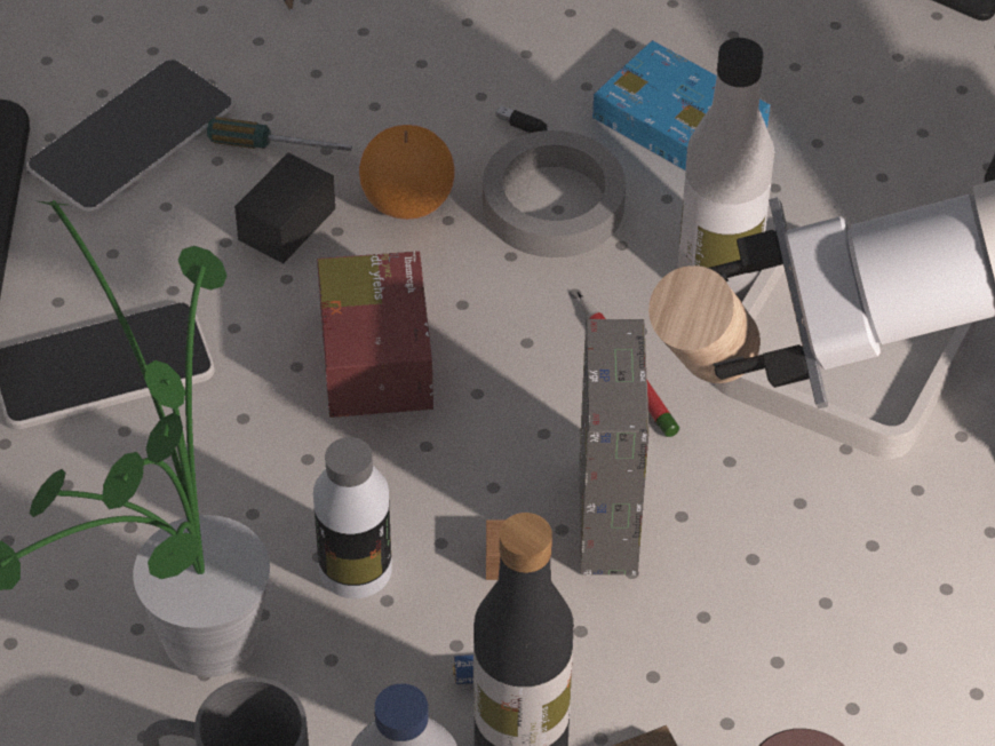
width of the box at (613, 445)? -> 0.04m
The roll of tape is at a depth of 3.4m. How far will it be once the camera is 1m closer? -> 2.4m
